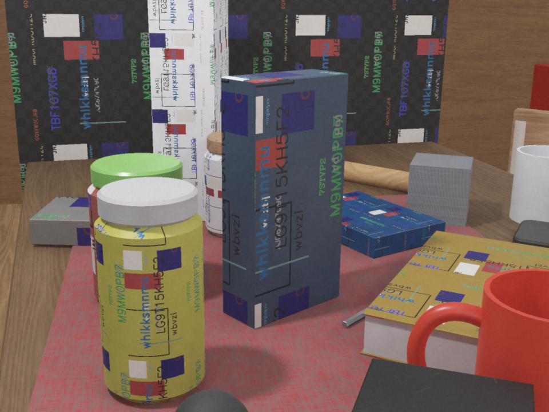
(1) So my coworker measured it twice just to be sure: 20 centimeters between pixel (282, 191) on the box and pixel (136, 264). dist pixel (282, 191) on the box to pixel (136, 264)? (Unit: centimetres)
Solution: 20
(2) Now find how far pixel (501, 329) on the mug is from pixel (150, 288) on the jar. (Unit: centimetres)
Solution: 25.6
